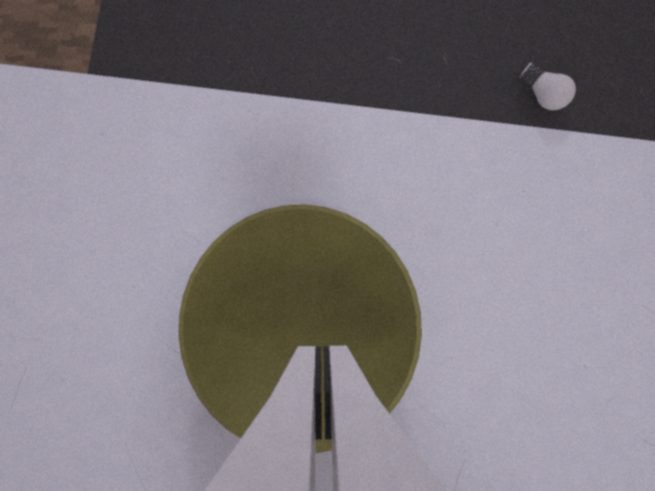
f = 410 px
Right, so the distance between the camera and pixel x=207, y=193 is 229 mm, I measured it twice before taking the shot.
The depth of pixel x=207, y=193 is 229 mm.
